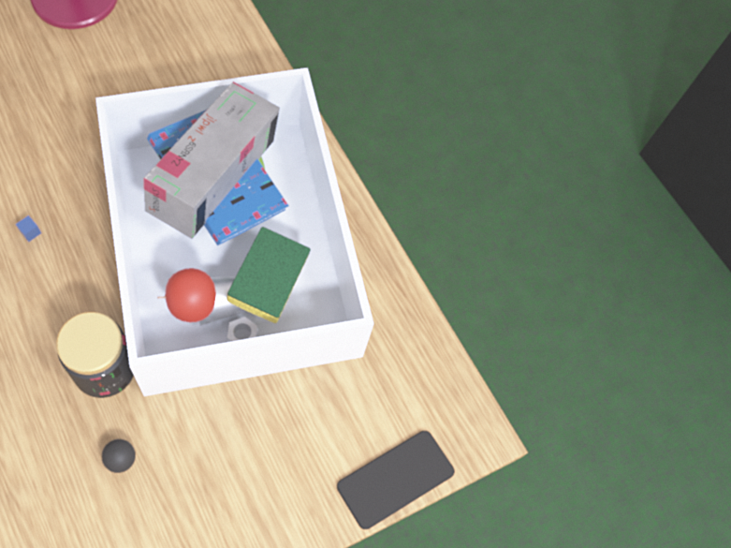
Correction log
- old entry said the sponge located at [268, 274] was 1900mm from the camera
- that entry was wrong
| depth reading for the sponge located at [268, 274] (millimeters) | 1049 |
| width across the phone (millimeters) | 69 |
